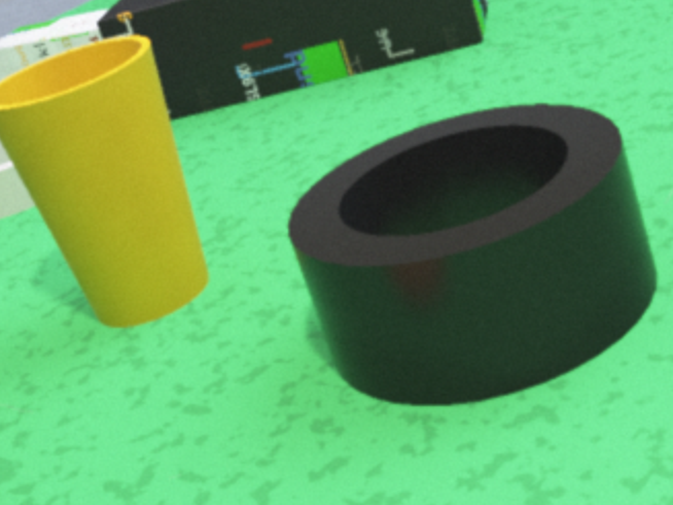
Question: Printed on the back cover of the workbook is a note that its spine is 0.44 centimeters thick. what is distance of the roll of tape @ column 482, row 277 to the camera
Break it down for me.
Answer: Physical size ≈ 10.4 cm
Opposite edges: (315, 310), (639, 202)
Size in pixels = √((639 - 315)² + (310 - 202)²) = 342 px
Focal length ≈ 1350 px
Distance from the camera = focal length · physical size / size in pixels = 1350 · 10.4 / 342 = 41.1 cm
